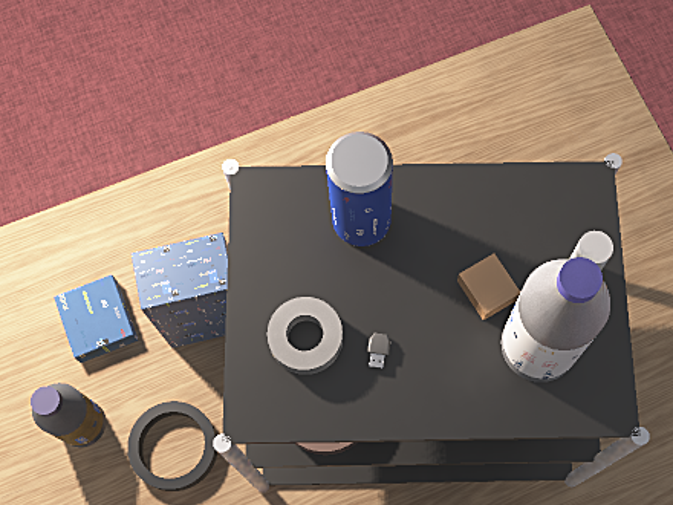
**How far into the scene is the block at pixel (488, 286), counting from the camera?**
~89.1 cm

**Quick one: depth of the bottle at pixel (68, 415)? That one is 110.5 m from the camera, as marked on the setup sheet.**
I think there's been a mix-up: it looks like 110.5 cm, not 110.5 m.

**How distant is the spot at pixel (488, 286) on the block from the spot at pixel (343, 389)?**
~15.4 cm

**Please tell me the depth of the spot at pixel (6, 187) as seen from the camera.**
~199.5 cm

